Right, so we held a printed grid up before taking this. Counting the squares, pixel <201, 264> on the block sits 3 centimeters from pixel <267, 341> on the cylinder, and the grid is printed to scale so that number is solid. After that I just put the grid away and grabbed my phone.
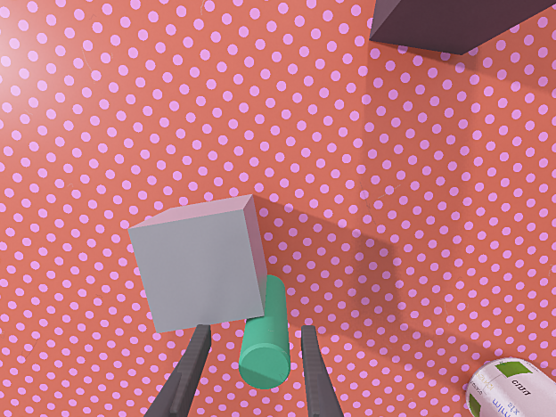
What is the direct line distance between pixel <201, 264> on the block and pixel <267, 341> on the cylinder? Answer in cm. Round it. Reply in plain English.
It's 3 centimeters, as stated.

